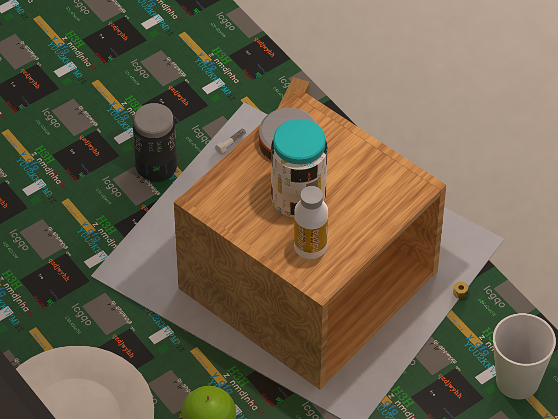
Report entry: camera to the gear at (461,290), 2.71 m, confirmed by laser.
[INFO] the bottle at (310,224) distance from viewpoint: 2.49 m.
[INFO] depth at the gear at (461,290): 2.71 m.
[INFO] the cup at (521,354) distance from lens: 2.65 m.
